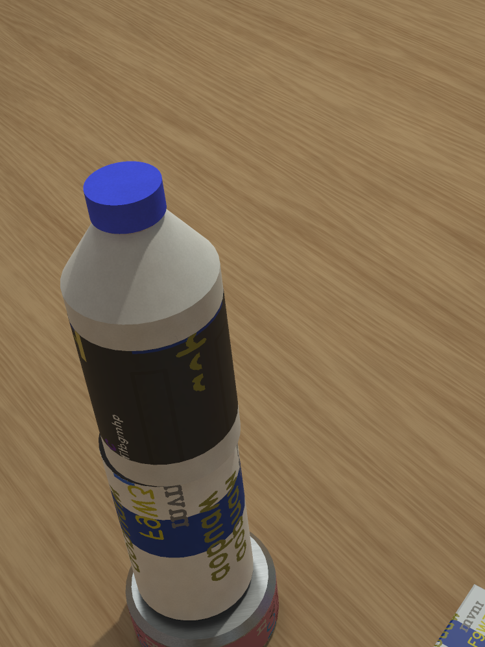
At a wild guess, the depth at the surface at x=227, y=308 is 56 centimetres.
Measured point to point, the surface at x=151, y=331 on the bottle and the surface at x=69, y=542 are 28.1 centimetres apart.
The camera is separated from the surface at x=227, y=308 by 76.1 centimetres.
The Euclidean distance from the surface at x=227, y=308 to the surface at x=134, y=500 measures 32.9 centimetres.
